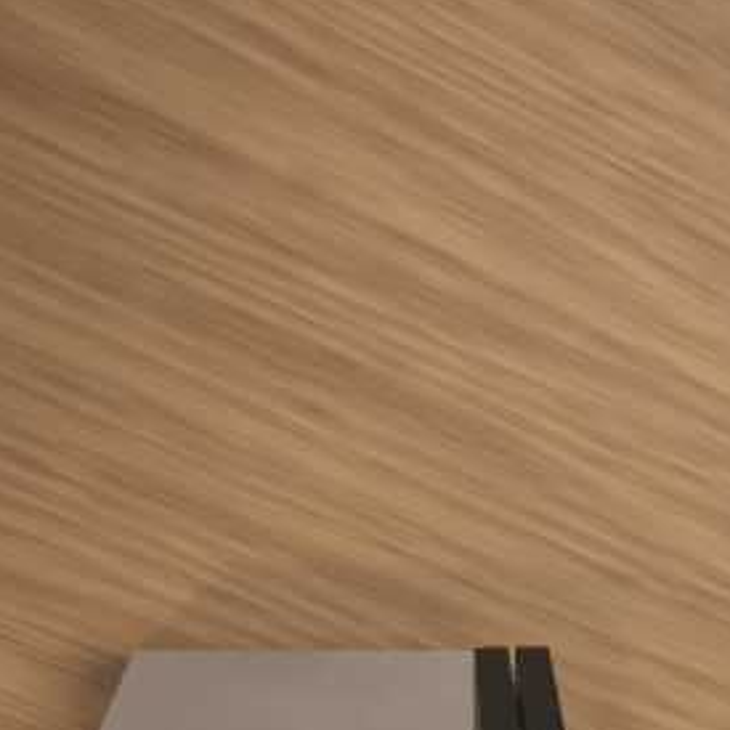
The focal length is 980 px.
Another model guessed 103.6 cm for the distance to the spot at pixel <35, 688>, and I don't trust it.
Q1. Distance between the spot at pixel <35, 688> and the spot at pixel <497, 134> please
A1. 22.4 cm or so.

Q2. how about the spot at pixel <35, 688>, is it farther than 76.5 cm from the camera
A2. no

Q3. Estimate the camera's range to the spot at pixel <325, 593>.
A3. About 30.1 cm from the camera.

